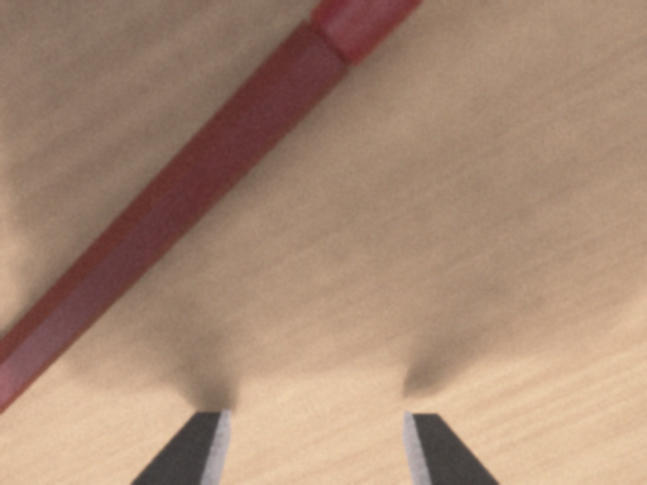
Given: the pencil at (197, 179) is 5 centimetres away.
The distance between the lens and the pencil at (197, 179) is 5 centimetres.
